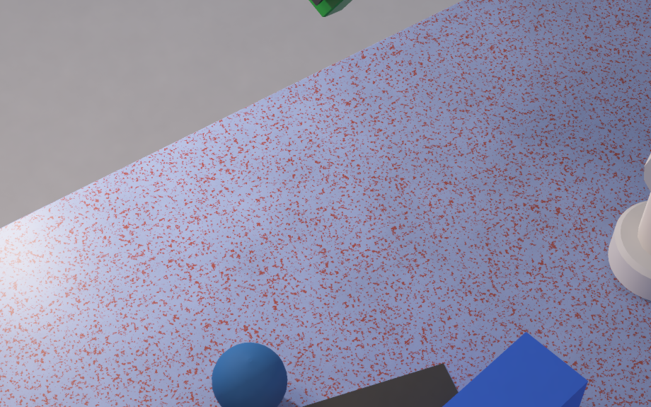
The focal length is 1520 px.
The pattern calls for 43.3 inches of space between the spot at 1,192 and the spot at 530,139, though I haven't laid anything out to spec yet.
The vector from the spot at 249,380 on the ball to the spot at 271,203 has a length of 8.5 inches.
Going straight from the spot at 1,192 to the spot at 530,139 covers 36.9 inches.
